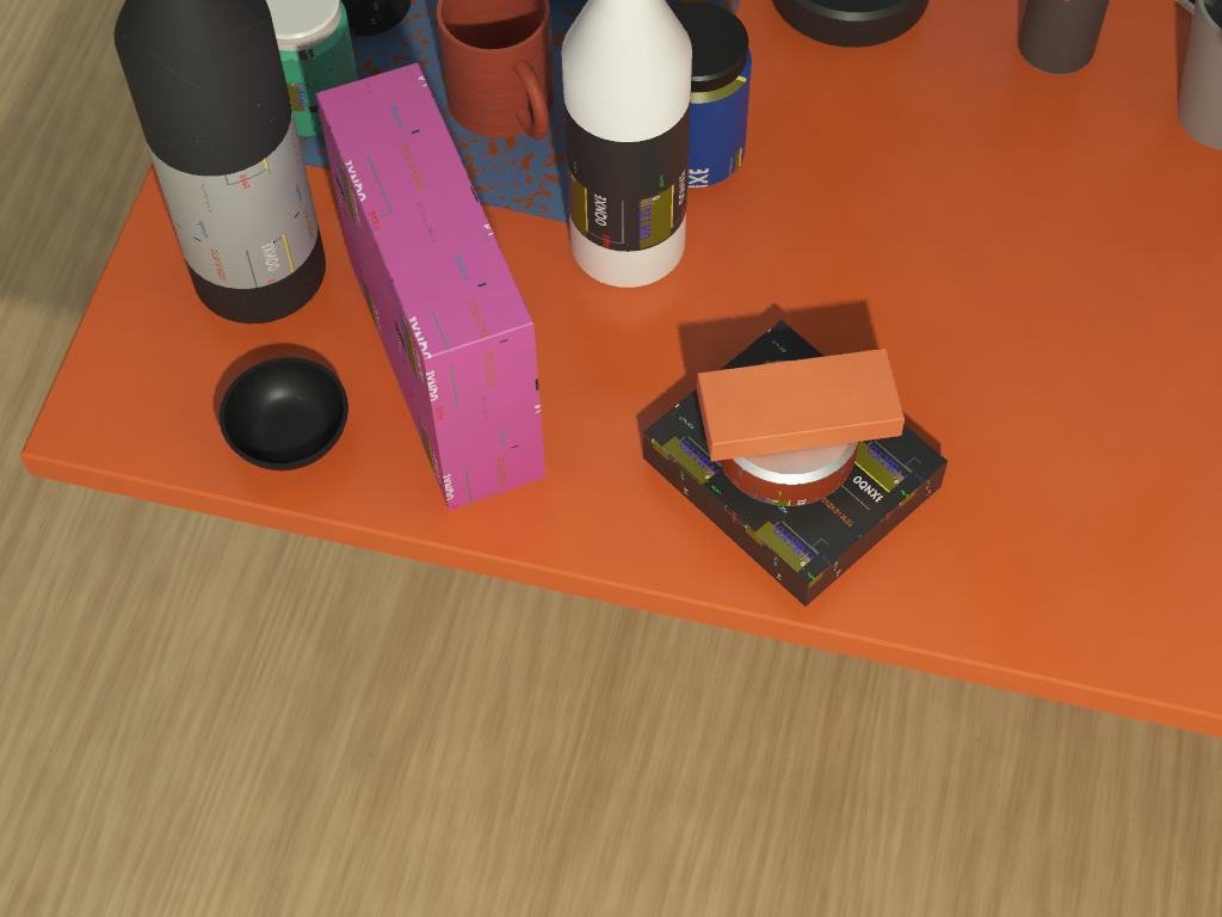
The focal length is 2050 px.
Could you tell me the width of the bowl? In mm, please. 78 mm
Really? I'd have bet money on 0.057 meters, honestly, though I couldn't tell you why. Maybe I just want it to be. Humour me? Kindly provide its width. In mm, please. 78 mm
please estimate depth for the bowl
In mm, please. 1287 mm
